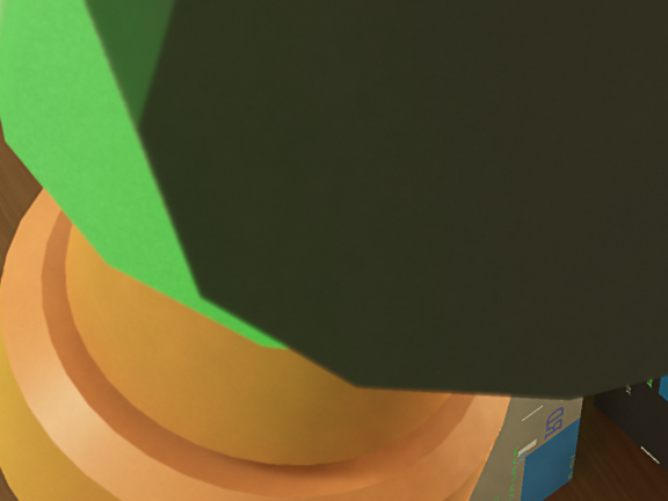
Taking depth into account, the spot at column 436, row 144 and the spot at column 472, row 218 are 0.01 m apart.
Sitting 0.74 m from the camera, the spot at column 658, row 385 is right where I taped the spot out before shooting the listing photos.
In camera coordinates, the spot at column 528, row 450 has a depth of 0.73 m.
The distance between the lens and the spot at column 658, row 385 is 0.74 m.
